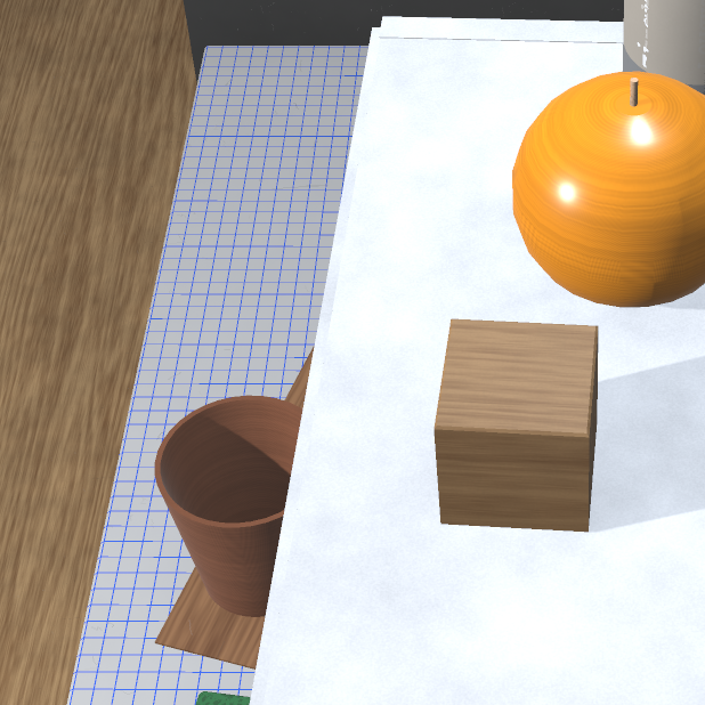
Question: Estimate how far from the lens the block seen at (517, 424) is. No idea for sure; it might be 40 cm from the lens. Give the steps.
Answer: Real size ~ 4.8 cm
Edge pixels: (436, 420), (596, 429)
Size in the image = sqrt((596 - 436)**2 + (429 - 420)**2) = 160 px
Focal length ~ 2040 px
Depth = focal length * real size / size in the image = 2040 * 4.8 / 160 = 61.2 cm
